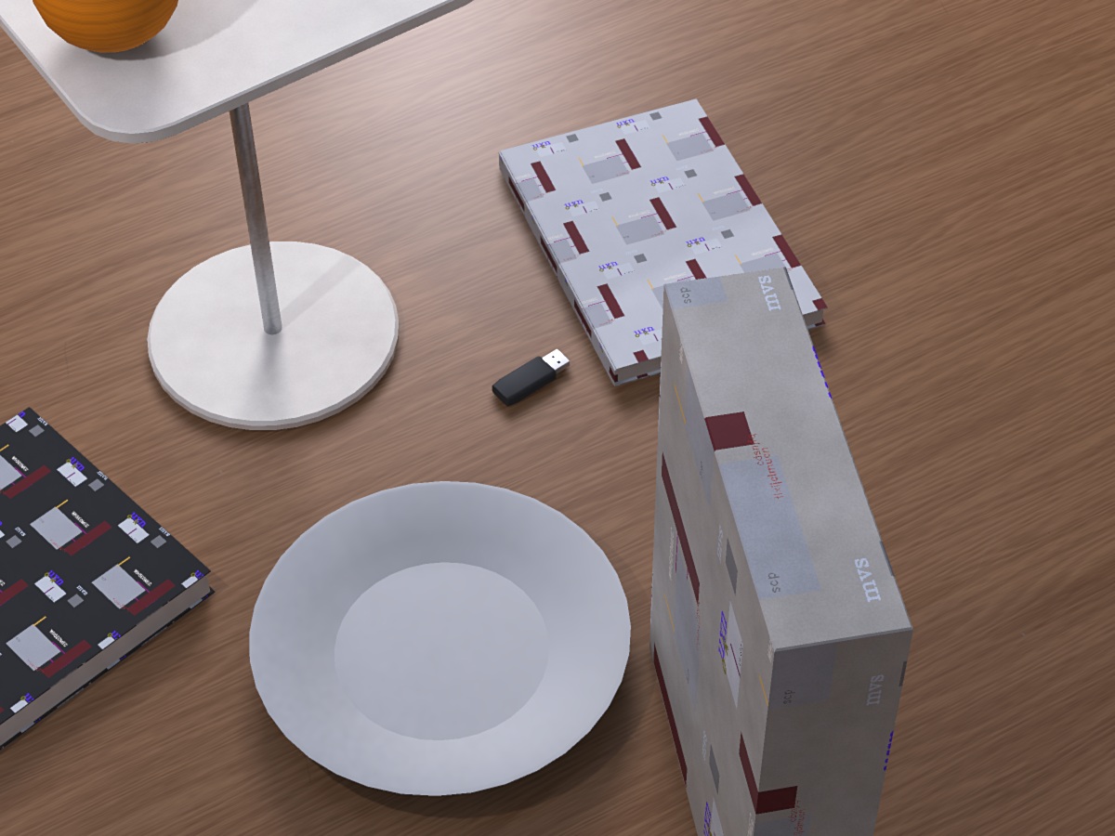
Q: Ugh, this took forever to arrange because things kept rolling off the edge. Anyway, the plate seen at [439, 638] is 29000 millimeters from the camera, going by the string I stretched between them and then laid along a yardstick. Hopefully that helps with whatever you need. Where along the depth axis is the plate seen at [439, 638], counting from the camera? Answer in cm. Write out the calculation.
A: 29000 millimeters can't be right, so I'll go by the picture.
Physical size ≈ 19.7 cm
Edge pixels: (250, 655), (629, 621)
Size in the image = sqrt((629 - 250)^2 + (655 - 621)^2) = 381 px
Focal length ≈ 2240 px
Distance = focal length * physical size / size in the image = 2240 * 19.7 / 381 = 115.8 cm
